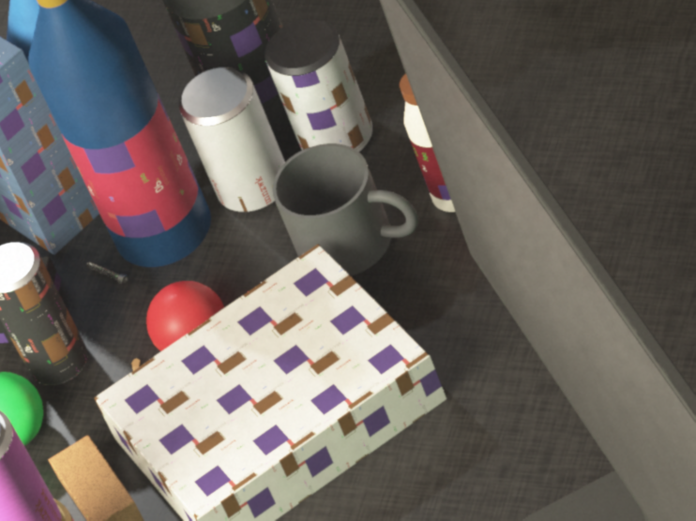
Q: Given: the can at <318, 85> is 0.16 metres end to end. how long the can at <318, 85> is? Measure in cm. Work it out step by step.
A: True span: about 16.0 cm (from the question)
Answer: 16.0 cm
